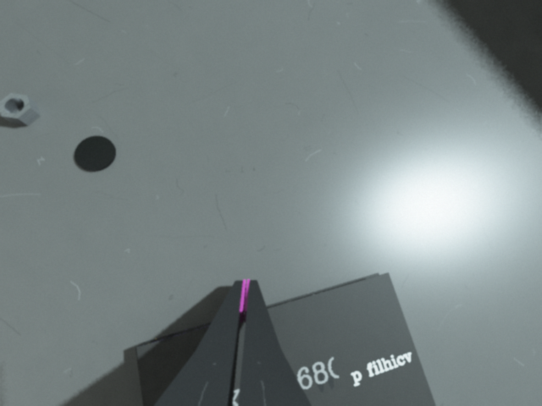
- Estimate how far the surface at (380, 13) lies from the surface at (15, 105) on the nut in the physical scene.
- around 27 centimetres
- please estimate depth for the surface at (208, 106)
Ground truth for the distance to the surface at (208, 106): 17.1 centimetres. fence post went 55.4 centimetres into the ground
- 17.1 centimetres
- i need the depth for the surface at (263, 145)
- around 16.8 centimetres
